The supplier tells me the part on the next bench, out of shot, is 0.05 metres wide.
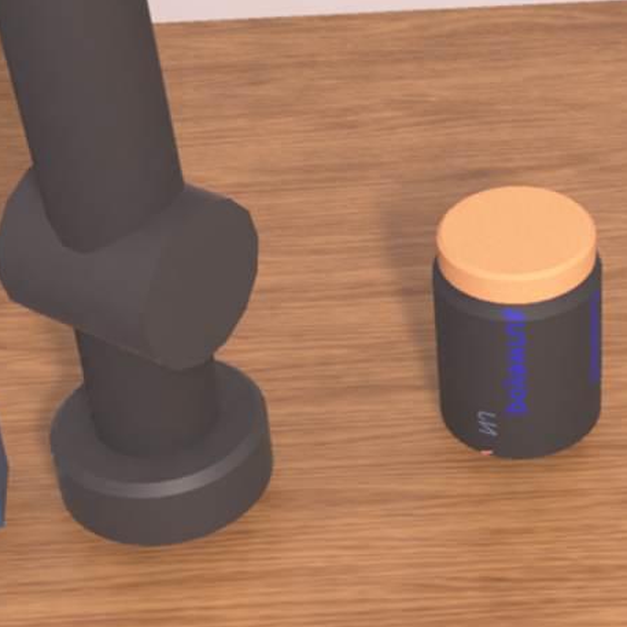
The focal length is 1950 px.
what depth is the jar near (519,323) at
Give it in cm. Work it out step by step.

Actual size ~ 6.8 cm
Edges: (435, 323), (601, 323)
Apparent size = 601 - 435 = 166 px
Distance = focal length * actual size / apparent size = 1950 * 6.8 / 166 = 79.9 cm
